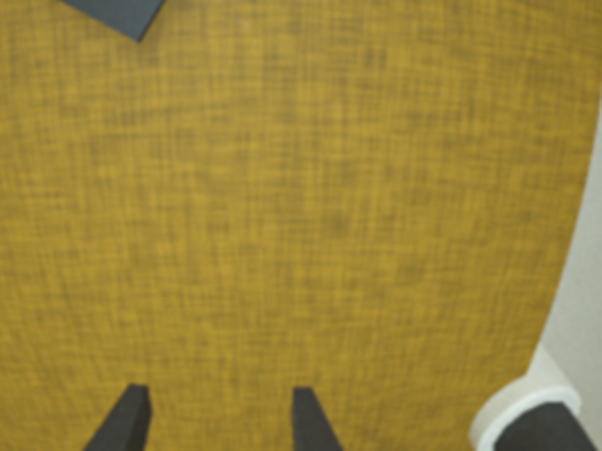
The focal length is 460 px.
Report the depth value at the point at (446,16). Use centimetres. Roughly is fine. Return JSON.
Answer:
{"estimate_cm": 19}
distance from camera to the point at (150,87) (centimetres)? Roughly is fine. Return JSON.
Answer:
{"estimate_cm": 19}
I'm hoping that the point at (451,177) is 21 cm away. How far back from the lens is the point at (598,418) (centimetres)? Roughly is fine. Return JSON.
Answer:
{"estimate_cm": 138}
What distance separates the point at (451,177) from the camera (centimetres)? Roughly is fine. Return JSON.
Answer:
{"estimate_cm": 22}
